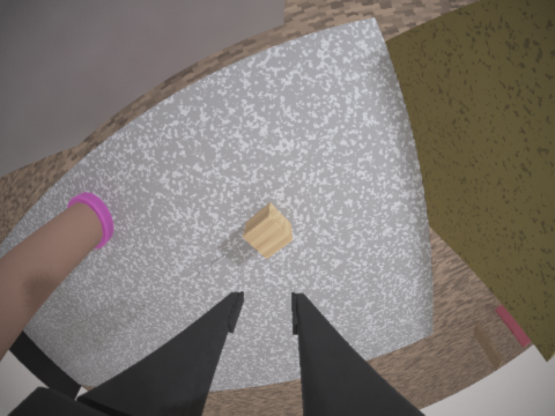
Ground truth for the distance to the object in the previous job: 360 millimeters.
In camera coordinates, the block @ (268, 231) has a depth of 285 millimeters.
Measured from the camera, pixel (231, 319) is 102 millimeters away.
